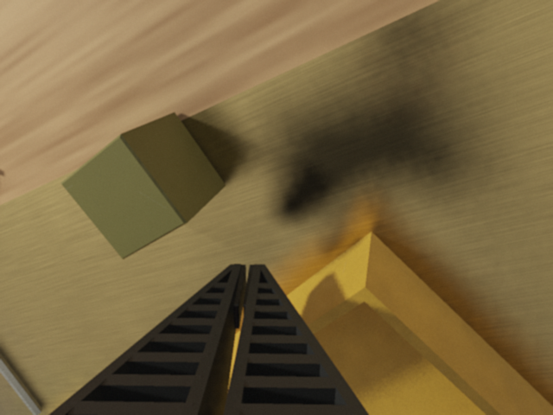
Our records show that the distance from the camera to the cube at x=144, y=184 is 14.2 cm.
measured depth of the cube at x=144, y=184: 14.2 cm
